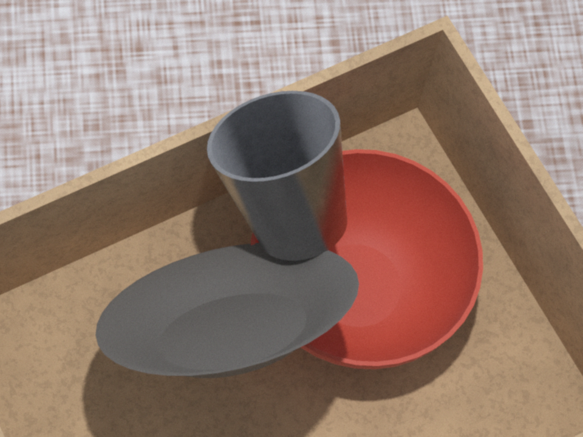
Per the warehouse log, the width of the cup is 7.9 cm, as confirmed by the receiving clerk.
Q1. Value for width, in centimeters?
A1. The span of the cup from edge to edge is 7.9 cm.

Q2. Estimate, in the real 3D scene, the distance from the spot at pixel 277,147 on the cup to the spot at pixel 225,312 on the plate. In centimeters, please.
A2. Between the spot at pixel 277,147 on the cup and the spot at pixel 225,312 on the plate, the distance is 11.8 cm.

